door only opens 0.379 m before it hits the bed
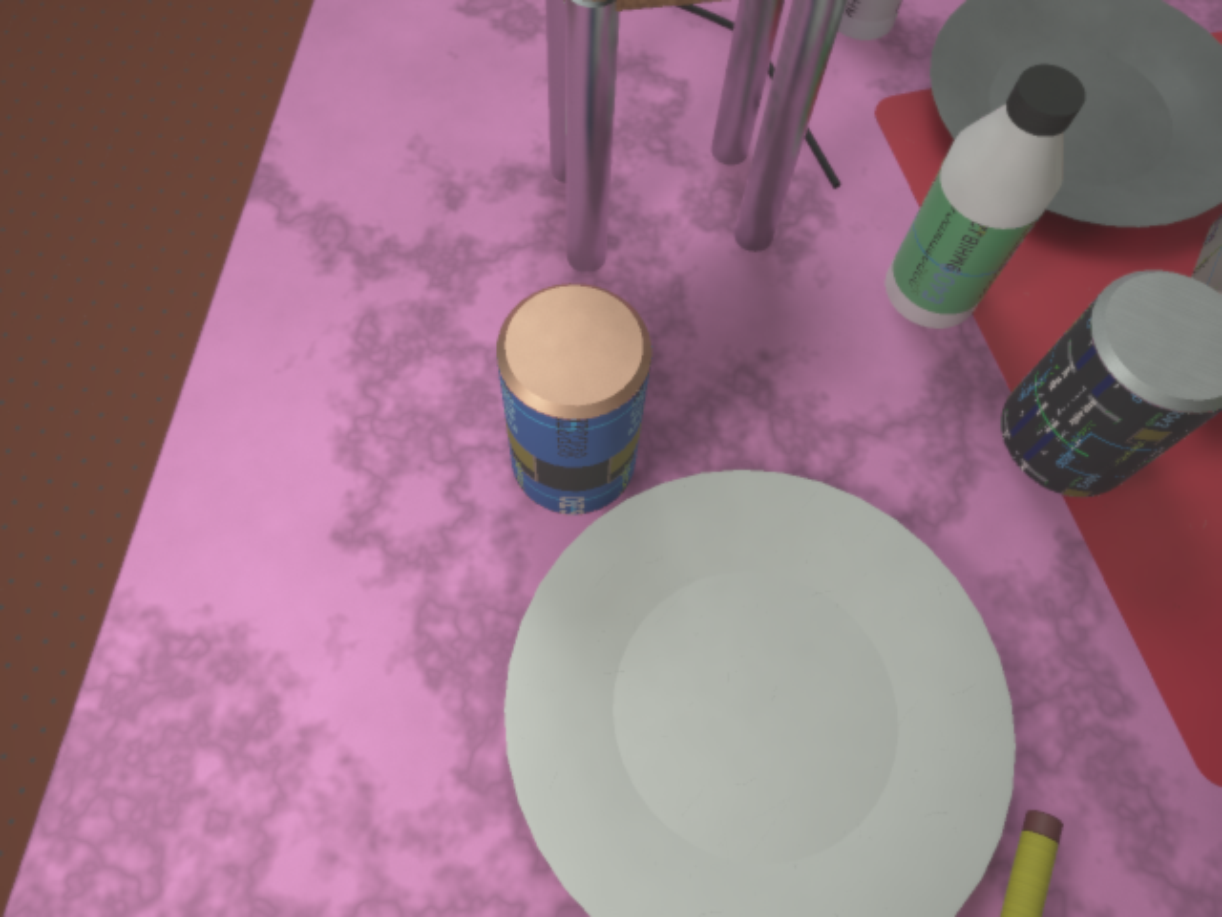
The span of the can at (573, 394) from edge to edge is 0.06 m.
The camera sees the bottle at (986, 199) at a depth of 0.462 m.
